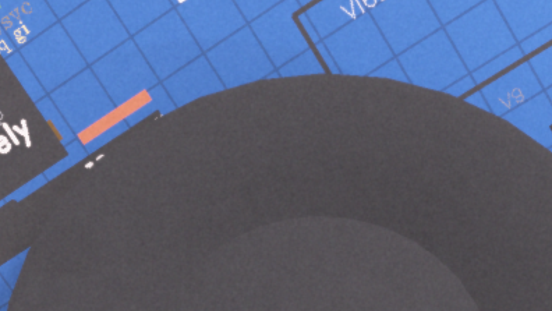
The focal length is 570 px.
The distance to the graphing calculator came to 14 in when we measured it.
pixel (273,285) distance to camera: 7 in
